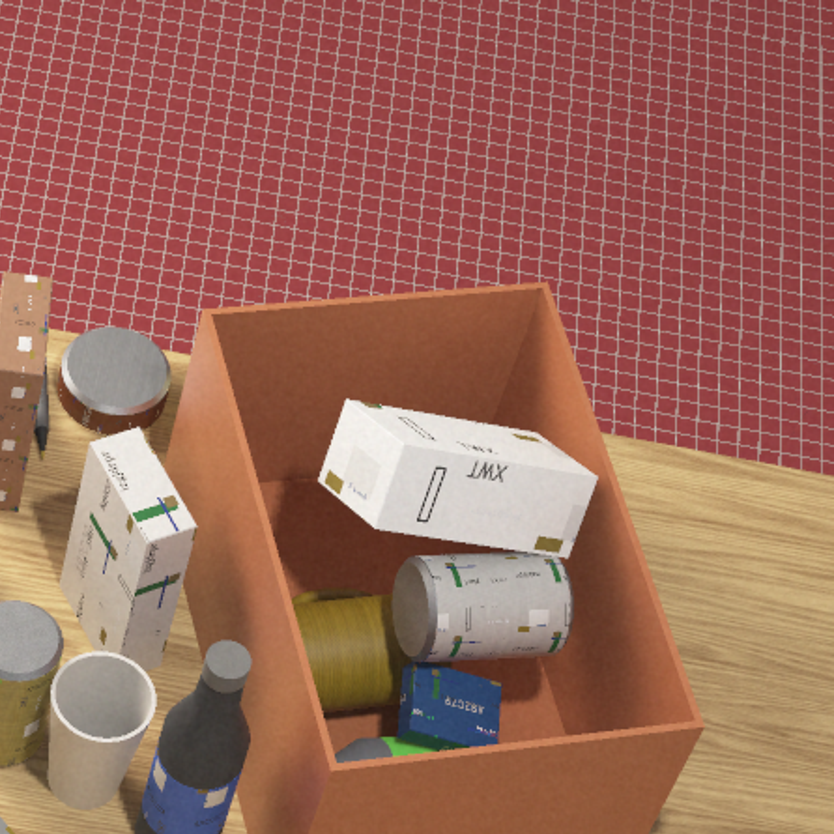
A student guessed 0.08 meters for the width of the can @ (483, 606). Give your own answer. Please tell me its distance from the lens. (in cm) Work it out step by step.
True size ≈ 7.3 cm
Edges: (481, 555), (485, 659)
Apparent size = sqrt((485 - 481)^2 + (659 - 555)^2) = 104 px
Focal length ≈ 3270 px
Depth = focal length * true size / apparent size = 3270 * 7.3 / 104 = 229.5 cm
